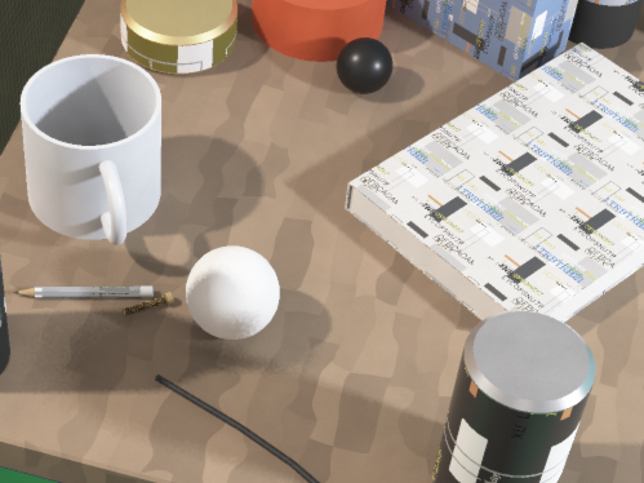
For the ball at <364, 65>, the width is 4 centimetres.
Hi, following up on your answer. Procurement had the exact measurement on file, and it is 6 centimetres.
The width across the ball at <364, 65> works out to 6 centimetres.
